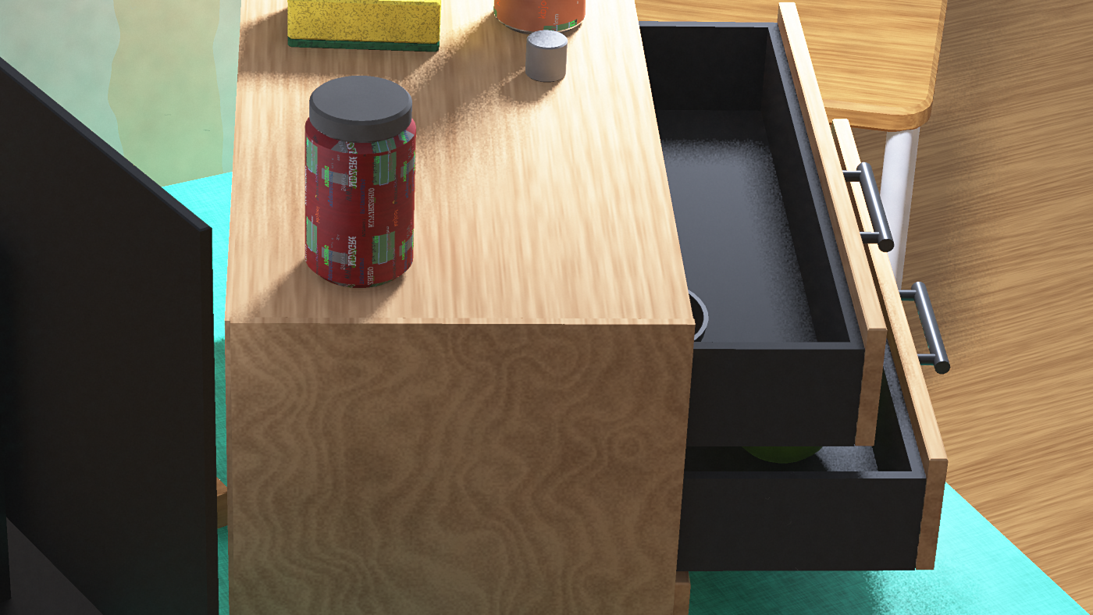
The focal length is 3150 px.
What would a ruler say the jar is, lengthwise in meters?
0.13
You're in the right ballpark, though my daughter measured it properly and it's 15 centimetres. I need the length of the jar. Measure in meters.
0.15
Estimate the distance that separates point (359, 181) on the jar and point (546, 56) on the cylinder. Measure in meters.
0.36
